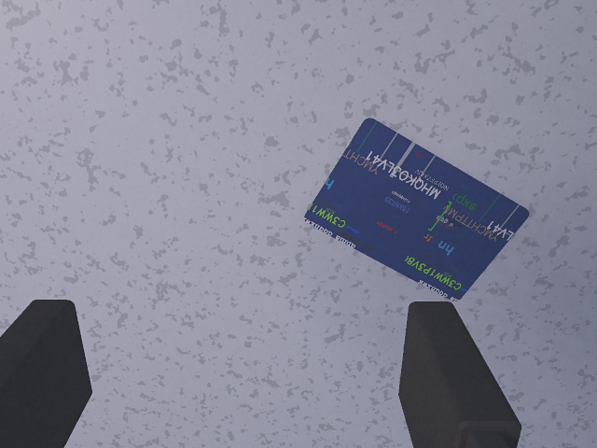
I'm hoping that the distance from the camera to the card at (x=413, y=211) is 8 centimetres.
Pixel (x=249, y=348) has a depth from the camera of 25 centimetres.
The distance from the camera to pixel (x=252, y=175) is 21 centimetres.
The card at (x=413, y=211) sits 22 centimetres from the camera.
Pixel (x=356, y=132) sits 20 centimetres from the camera.
